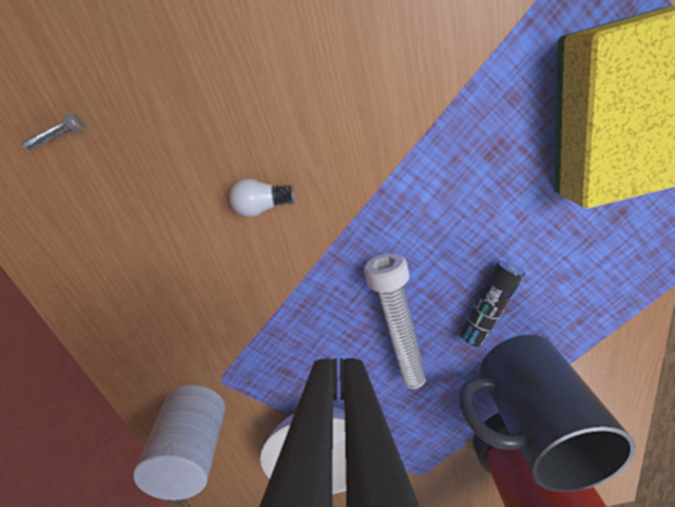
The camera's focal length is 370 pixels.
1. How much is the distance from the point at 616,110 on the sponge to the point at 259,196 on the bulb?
My estimate is 0.211 meters.
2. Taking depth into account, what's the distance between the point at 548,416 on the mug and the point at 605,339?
Looks like 0.124 meters.
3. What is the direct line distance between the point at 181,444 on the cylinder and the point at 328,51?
Estimated: 0.292 meters.
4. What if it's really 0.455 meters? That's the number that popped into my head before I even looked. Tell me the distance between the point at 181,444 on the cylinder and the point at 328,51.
roughly 0.292 meters
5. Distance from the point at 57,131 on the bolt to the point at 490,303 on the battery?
~0.311 meters
